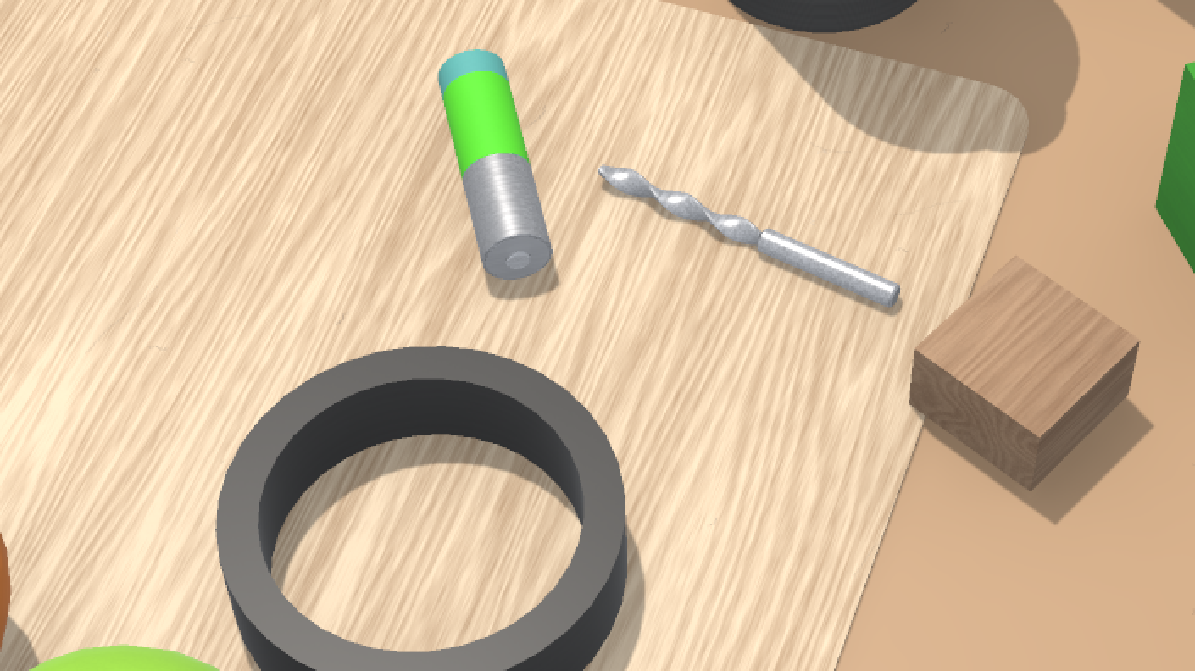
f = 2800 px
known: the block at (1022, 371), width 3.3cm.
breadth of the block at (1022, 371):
3.3cm.
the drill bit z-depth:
52.7cm.
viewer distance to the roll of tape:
49.9cm.
